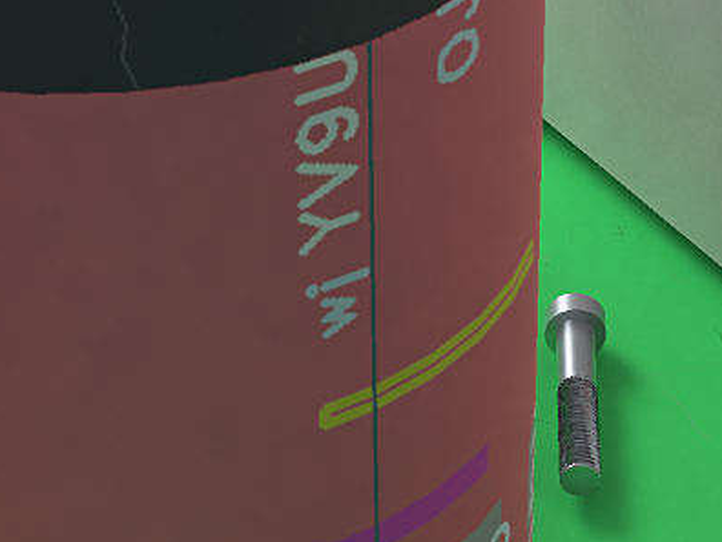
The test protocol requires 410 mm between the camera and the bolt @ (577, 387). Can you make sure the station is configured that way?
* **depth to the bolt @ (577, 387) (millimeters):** 428
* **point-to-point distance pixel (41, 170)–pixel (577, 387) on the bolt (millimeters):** 208
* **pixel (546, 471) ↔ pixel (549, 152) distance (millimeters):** 84
